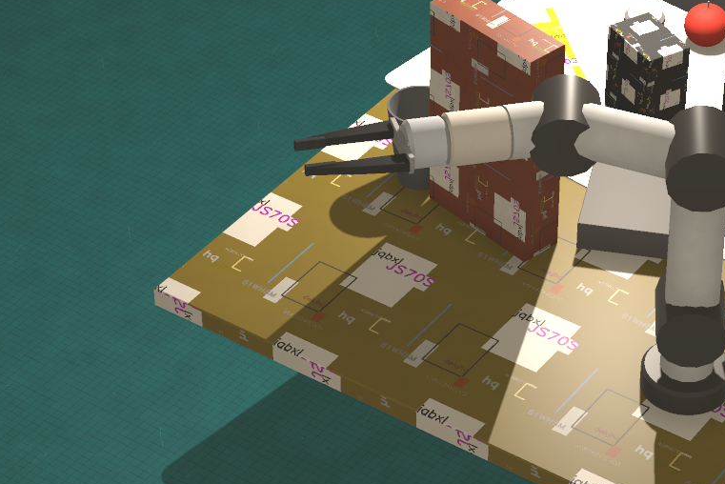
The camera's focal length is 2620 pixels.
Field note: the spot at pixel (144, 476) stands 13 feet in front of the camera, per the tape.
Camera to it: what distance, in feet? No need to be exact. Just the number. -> 13
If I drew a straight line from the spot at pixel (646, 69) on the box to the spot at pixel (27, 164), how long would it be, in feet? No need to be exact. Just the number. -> 5
